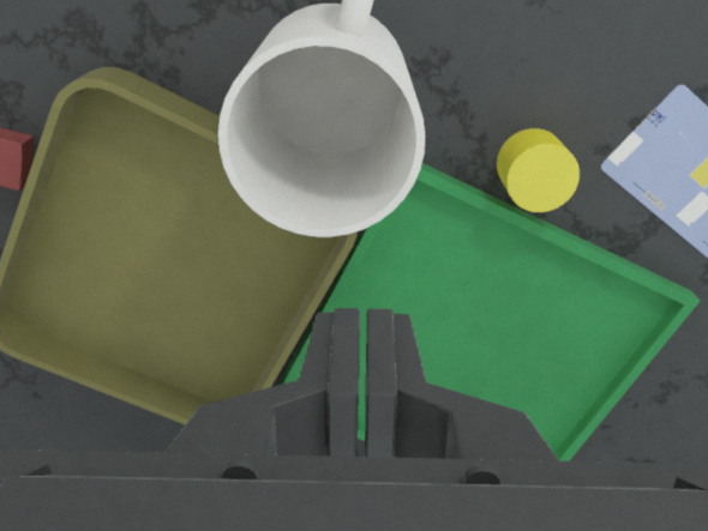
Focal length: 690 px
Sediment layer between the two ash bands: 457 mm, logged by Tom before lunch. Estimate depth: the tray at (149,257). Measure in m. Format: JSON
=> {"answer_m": 0.372}
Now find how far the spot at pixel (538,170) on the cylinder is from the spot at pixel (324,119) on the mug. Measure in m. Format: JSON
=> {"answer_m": 0.105}
